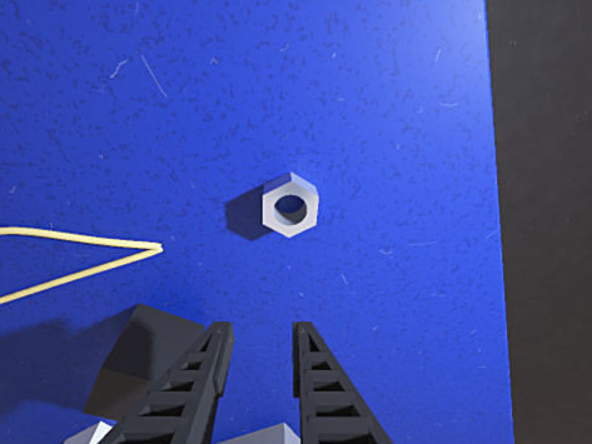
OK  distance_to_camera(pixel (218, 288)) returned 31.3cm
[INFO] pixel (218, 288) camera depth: 31.3cm
